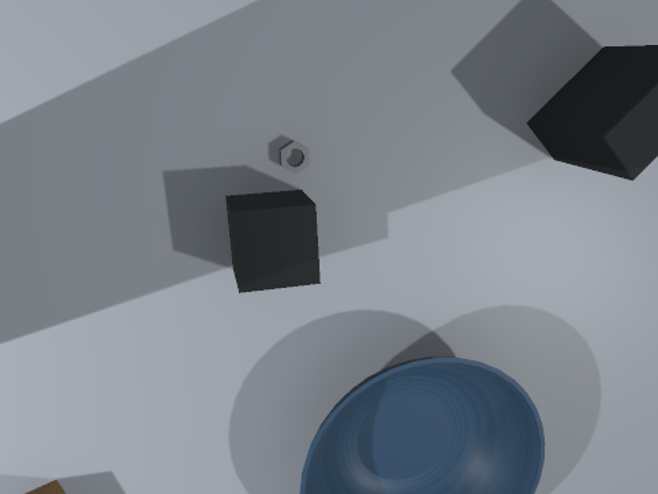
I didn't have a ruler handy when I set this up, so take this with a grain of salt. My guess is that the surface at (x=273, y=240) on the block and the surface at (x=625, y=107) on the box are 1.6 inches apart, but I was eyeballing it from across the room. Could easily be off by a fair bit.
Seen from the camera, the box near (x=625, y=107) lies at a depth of 13.4 inches.
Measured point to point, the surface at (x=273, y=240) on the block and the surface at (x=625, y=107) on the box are 7.8 inches apart.
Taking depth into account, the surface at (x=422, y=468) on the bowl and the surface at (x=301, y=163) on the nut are 9.3 inches apart.
